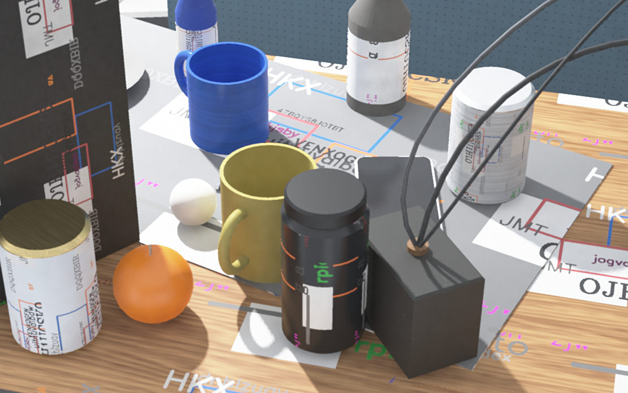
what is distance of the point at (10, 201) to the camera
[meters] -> 1.108
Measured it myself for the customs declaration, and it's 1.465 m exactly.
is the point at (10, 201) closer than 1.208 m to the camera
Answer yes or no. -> no
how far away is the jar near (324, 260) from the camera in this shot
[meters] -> 1.381
